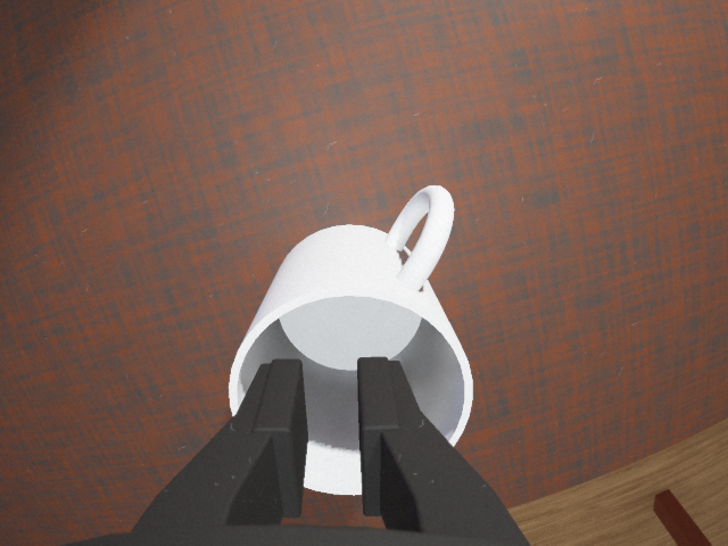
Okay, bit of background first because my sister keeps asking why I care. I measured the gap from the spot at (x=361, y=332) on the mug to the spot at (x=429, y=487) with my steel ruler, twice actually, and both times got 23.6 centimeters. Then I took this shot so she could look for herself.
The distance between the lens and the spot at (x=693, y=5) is 26.3 centimeters.
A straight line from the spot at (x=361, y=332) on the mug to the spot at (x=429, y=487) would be 23.6 centimeters long.
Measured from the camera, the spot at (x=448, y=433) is 20.8 centimeters away.
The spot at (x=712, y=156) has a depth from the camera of 29.6 centimeters.
